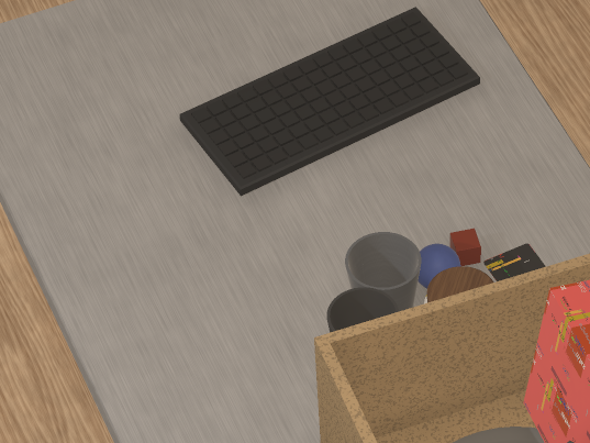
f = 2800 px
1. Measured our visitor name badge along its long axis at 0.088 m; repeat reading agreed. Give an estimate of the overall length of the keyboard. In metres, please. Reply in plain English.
around 0.3 m
